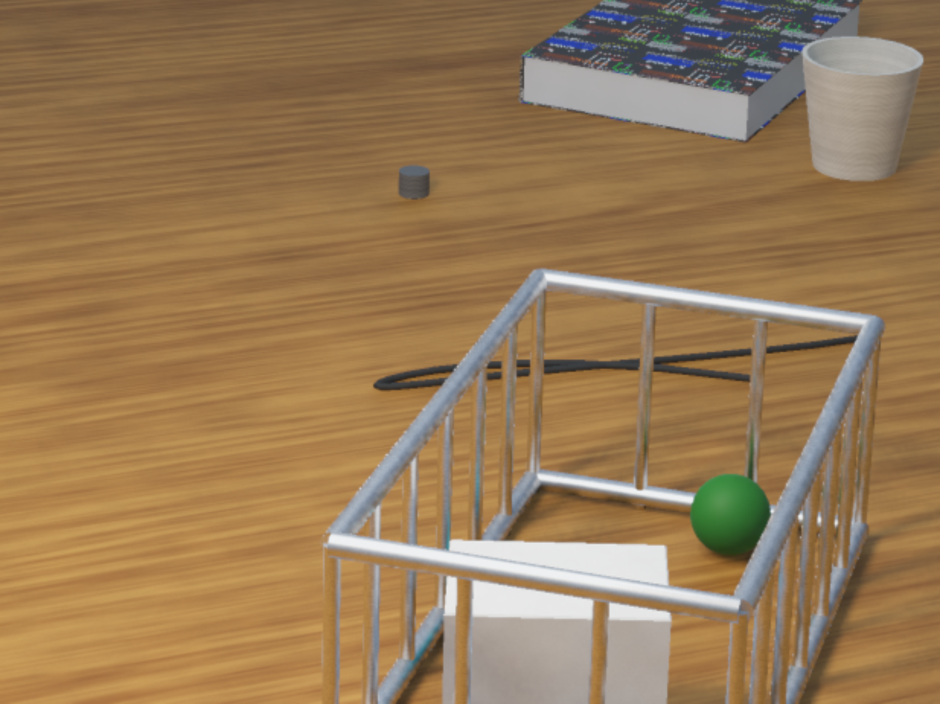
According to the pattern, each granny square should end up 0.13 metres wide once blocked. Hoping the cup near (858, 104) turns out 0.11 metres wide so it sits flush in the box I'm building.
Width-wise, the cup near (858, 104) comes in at 0.07 metres.
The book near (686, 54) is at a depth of 2.07 metres.
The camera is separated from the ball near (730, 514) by 1.42 metres.
